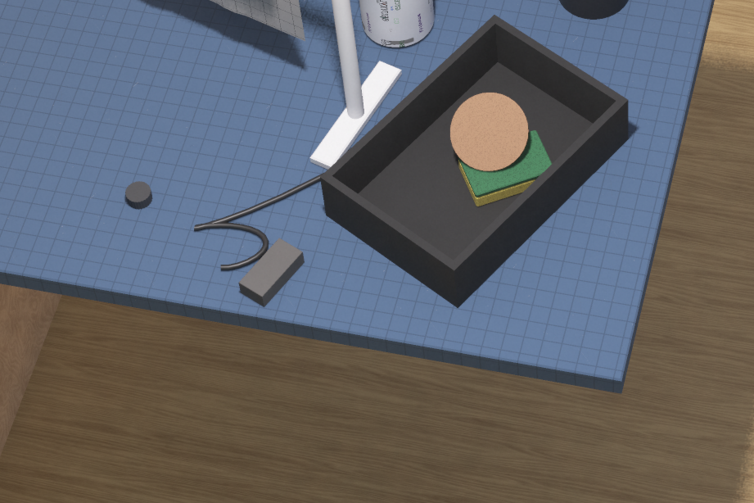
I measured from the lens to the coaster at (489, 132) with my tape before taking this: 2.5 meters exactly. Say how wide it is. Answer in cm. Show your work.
Depth = 250.0 cm (given)
Edges: (450, 131), (528, 131)
Span in pixels = 528 - 450 = 78 px
Focal length ≈ 2730 px
Actual span = depth · span in pixels / focal length = 250.0 · 78 / 2730 = 7.1 cm
